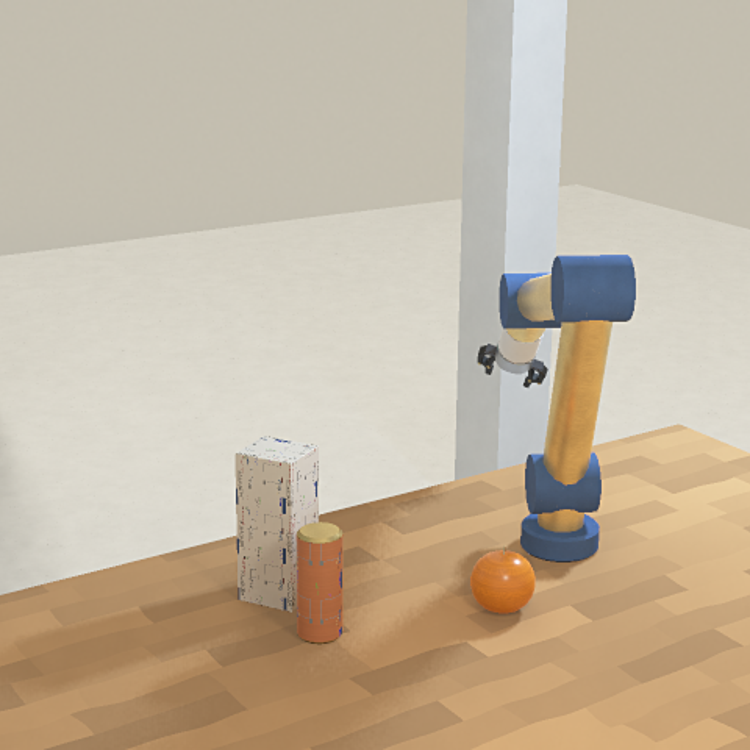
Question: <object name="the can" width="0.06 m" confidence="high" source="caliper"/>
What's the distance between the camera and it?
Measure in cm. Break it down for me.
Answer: Actual span ~ 6.0 cm (from the question)
Edge pixels: (297, 582), (341, 582)
Span in pixels = 341 - 297 = 44 px
Focal length ~ 1530 px
Depth = focal length * actual span / span in pixels = 1530 * 6.0 / 44 = 208.6 cm
